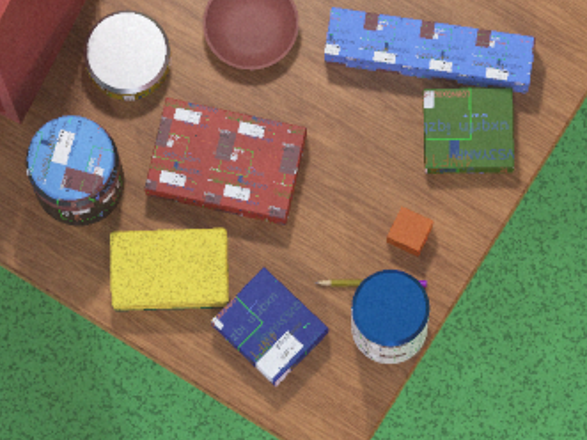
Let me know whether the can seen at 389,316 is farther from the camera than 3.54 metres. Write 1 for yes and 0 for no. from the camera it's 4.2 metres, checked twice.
1
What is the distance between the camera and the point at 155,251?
4.32 metres
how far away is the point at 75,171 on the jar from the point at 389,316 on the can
0.42 metres
